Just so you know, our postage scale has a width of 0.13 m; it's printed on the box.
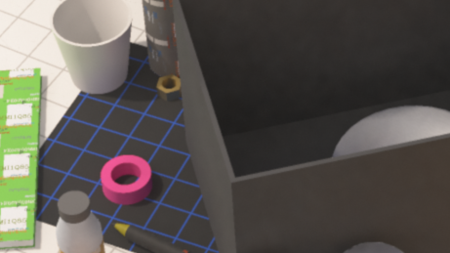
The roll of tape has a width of 0.05 m.
